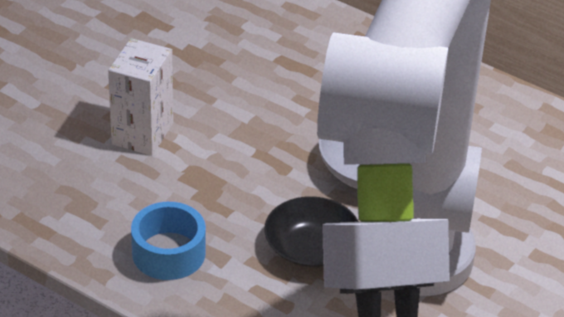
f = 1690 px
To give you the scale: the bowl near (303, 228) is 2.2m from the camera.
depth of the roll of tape It's 2.18m away.
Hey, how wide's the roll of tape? 0.09m wide.
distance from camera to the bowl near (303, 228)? The camera is 2.2m from the bowl near (303, 228).
